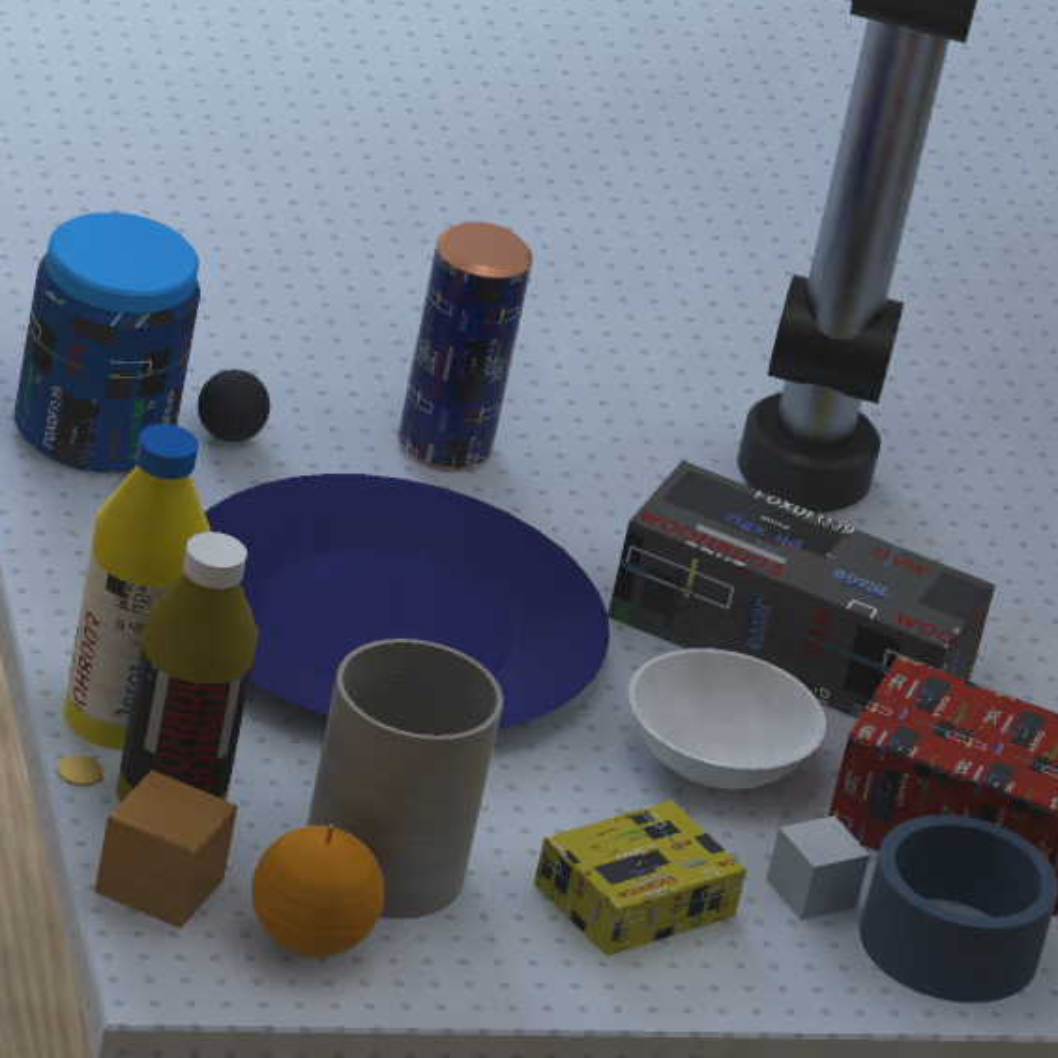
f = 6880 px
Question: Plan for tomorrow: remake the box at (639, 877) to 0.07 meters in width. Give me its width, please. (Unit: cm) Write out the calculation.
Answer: Distance: about 346.1 cm
Endpoints: (554, 903), (726, 850)
Size in pixels = sqrt((726 - 554)^2 + (903 - 850)^2) = 180 px
Physical size = distance * size in pixels / focal length = 346.1 * 180 / 6880 = 9.1 cm
